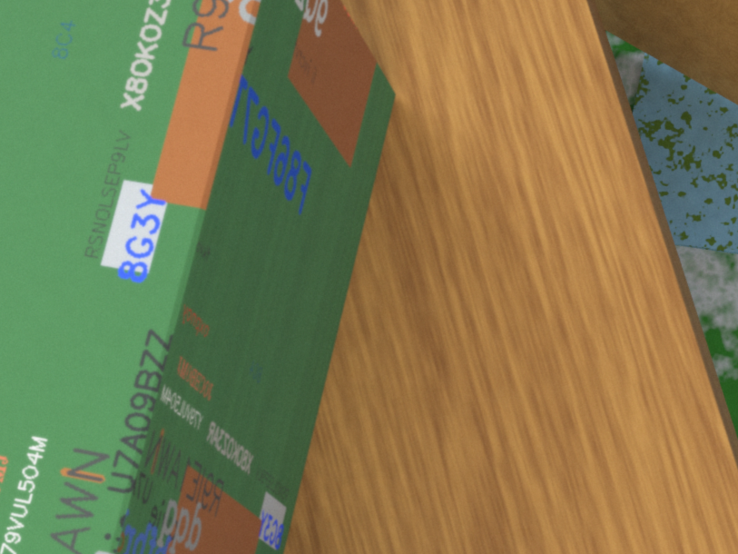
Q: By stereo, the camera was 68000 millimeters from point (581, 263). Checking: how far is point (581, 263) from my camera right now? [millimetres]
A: 68000 millimeters can't be right. It looks like about 473 millimeters.
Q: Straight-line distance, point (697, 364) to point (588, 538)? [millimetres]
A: About 39 millimeters.
